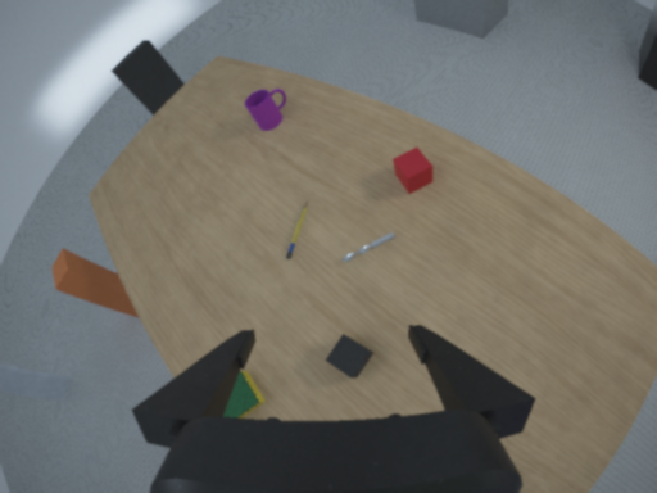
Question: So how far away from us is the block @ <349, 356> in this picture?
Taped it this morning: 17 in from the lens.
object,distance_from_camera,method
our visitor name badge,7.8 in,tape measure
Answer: I'll go with the given 17 in.

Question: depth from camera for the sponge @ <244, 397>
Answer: It's 18.5 in away.

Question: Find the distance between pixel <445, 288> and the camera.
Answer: Depth: 18.7 in.

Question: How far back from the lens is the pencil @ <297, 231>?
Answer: That's 23.1 in.

